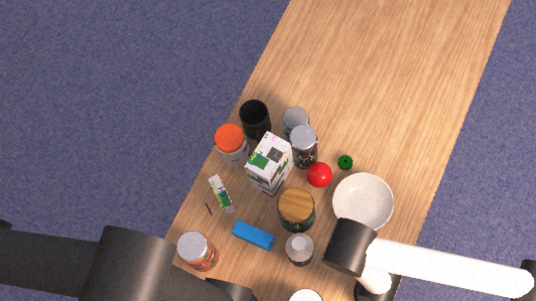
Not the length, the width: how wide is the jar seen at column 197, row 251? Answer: About 6cm.
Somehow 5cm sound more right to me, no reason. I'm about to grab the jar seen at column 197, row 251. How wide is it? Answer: roughly 6cm
